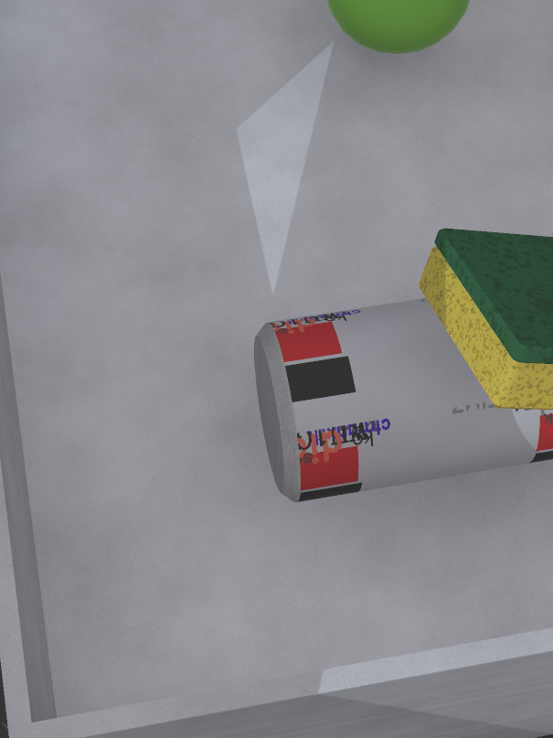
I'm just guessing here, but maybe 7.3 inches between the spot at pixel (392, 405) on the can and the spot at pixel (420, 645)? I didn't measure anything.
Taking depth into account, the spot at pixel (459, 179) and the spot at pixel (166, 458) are 7 inches apart.
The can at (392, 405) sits 20.5 inches from the camera.
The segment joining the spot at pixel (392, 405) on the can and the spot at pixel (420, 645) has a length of 3.6 inches.
